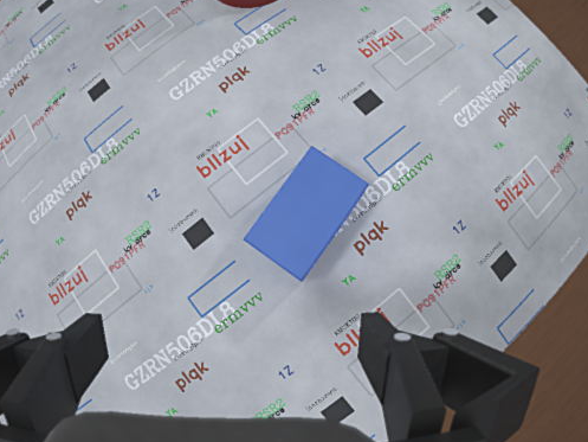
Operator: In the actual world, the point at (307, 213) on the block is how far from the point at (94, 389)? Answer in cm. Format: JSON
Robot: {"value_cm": 23.1}
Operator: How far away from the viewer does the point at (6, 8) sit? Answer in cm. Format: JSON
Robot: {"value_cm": 35.2}
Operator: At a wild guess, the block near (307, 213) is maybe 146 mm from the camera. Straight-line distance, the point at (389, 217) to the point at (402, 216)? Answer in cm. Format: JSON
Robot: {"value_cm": 1.1}
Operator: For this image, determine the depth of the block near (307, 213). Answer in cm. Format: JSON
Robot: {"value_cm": 25.1}
